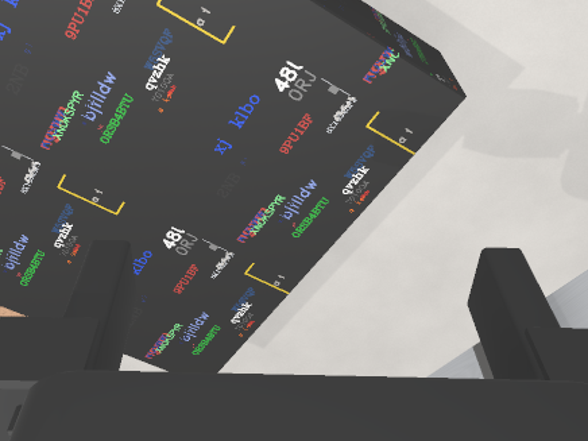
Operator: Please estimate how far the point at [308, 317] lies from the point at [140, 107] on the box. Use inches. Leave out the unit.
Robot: 7.1
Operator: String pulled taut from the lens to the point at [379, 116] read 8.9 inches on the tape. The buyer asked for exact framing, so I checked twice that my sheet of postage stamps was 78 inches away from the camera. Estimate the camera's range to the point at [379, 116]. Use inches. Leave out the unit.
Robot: 8.9
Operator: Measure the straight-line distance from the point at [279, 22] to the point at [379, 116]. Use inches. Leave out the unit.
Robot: 2
